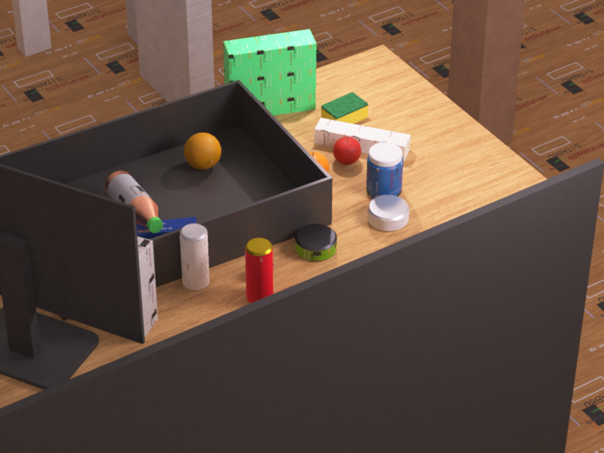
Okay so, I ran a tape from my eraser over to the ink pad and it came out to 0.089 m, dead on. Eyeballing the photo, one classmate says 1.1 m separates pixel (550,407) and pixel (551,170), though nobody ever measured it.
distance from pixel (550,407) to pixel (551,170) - 1.36 m
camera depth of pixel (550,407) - 3.99 m
